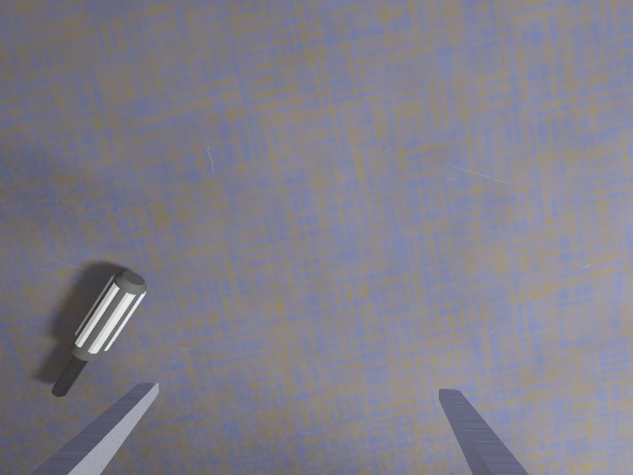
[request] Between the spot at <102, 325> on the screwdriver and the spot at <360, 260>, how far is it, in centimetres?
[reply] 16.1 centimetres
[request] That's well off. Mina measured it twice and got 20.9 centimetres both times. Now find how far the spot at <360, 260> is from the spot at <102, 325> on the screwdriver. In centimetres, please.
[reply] 20.9 centimetres
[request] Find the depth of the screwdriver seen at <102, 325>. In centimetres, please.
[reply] 28.7 centimetres
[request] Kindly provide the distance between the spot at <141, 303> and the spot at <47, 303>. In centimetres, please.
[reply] 8.1 centimetres
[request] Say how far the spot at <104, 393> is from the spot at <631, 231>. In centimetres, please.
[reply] 46.2 centimetres
